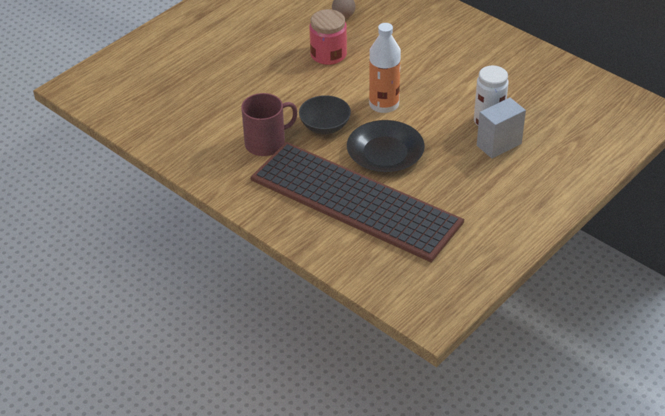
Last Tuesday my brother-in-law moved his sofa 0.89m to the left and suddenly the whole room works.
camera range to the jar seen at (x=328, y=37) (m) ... 2.74
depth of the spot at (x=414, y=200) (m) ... 2.46
